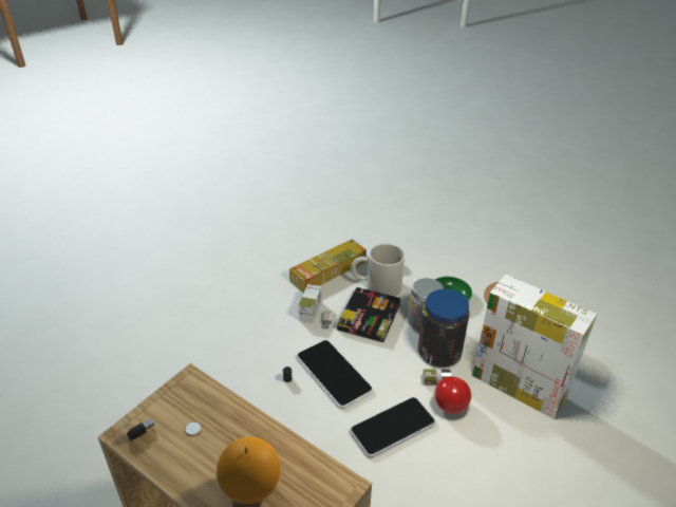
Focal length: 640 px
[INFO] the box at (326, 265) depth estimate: 1.4 metres
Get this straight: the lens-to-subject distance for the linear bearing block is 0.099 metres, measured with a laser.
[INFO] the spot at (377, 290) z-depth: 1.36 metres
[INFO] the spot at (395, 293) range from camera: 1.37 metres
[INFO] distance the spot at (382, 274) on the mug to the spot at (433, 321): 0.21 metres
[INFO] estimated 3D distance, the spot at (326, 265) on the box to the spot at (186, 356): 0.36 metres
